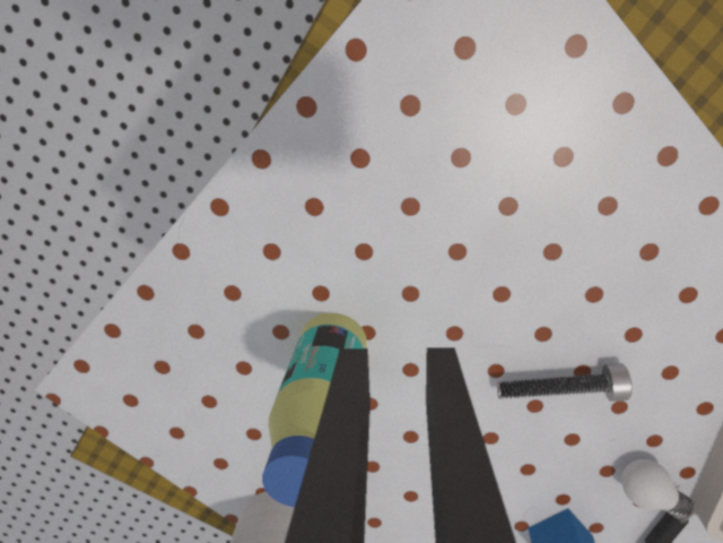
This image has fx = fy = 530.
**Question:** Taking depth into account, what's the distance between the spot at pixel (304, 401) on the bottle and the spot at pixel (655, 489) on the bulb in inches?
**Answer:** 9.6 inches.

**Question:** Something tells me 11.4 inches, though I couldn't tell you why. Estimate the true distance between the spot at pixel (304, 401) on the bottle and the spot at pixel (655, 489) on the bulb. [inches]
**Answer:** 9.6 inches.

